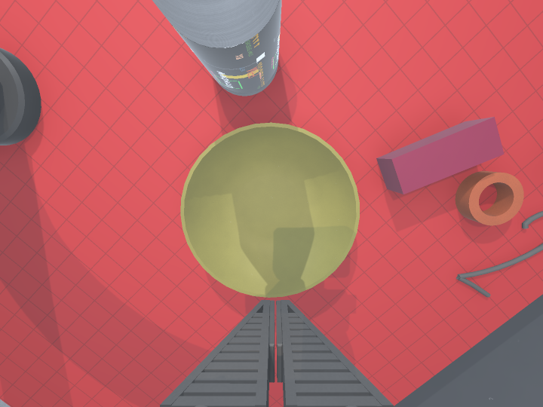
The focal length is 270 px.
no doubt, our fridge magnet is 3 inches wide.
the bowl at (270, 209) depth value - 10 inches
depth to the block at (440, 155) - 9 inches
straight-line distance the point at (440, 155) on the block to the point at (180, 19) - 9 inches
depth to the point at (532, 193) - 10 inches
